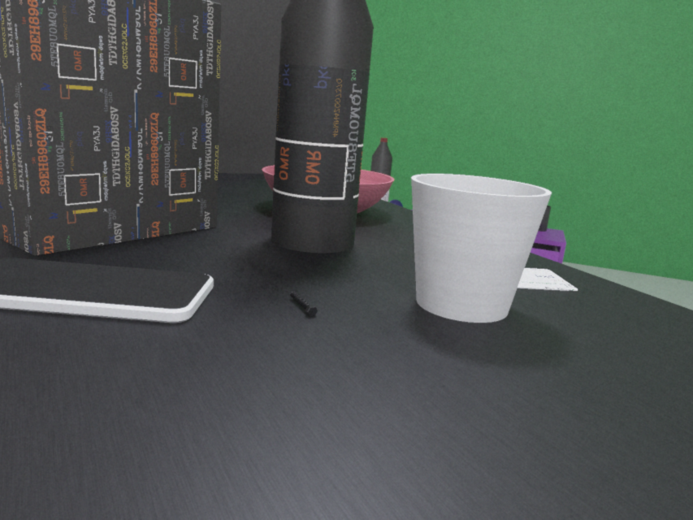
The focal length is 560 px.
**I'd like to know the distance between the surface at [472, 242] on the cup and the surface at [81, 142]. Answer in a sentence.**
The vector from the surface at [472, 242] on the cup to the surface at [81, 142] has a length of 292 mm.

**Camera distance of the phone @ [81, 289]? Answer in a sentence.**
In camera coordinates, the phone @ [81, 289] has a depth of 326 mm.

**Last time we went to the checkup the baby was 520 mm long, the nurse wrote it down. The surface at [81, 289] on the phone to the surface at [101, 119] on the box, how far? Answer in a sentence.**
A straight line from the surface at [81, 289] on the phone to the surface at [101, 119] on the box would be 158 mm long.

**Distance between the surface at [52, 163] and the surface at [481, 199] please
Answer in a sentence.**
The straight-line distance between the surface at [52, 163] and the surface at [481, 199] is 300 mm.

